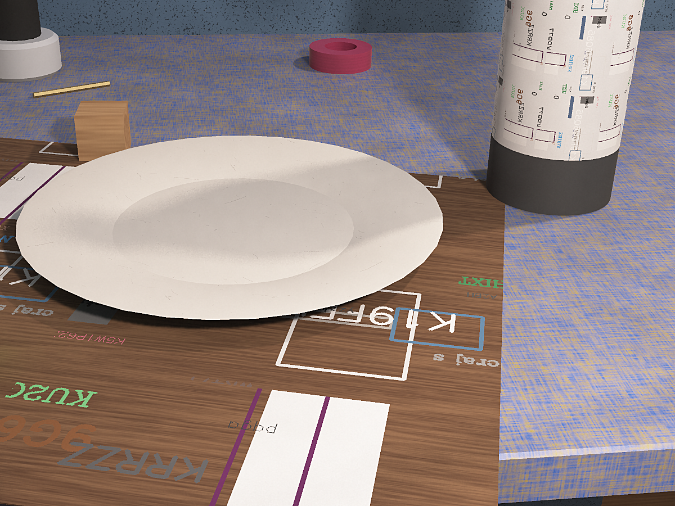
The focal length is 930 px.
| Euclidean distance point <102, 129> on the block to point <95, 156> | 0.02 meters |
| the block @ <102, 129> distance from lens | 0.69 meters |
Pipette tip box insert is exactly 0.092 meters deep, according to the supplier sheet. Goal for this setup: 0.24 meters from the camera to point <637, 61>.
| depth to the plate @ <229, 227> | 0.59 meters |
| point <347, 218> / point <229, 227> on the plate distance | 0.08 meters |
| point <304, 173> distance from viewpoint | 0.67 meters |
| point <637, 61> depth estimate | 0.97 meters |
